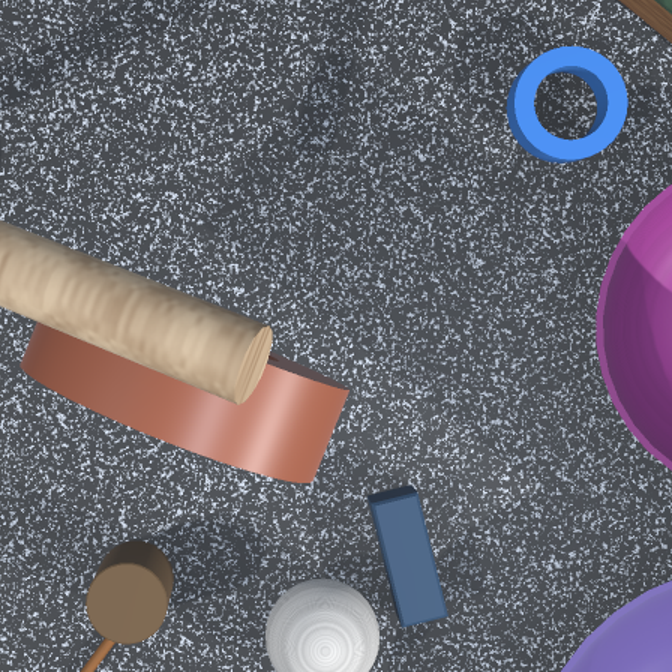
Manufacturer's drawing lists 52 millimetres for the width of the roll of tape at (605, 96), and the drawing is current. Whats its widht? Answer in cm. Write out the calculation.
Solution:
True size ~ 5.2 cm, as given
There's nothing to calculate: the width is 5.2 cm.
